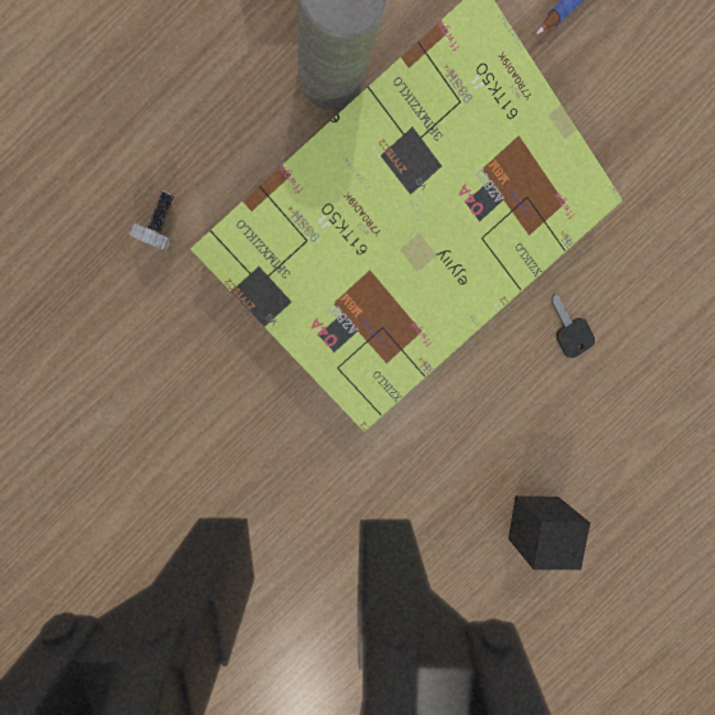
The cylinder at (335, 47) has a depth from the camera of 16.7 cm.
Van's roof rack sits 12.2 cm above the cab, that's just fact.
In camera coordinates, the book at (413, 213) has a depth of 22 cm.
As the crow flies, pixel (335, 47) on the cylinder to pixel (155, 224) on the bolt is 11.9 cm.
